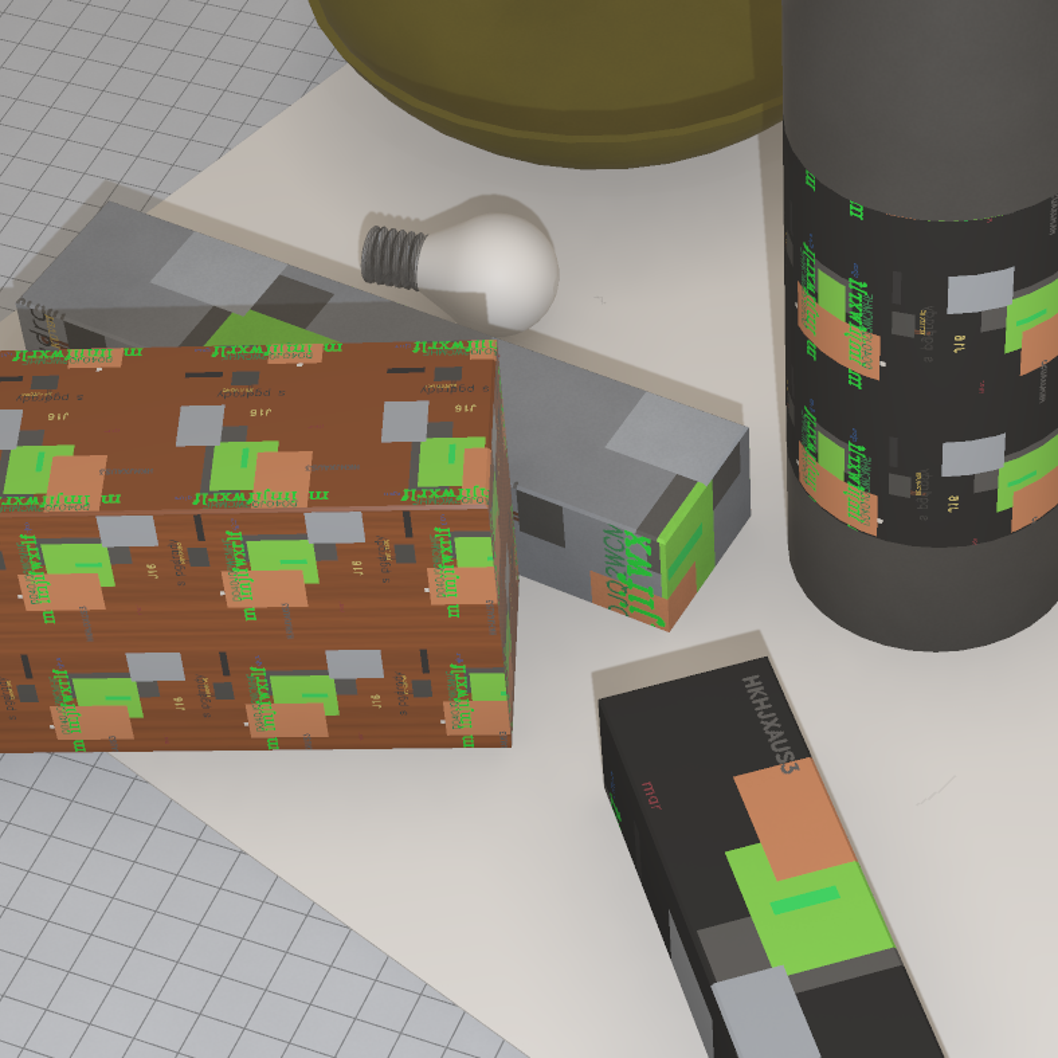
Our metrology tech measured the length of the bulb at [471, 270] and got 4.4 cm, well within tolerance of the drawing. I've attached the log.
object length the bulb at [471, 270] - 4.4 cm
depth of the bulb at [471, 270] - 76.9 cm
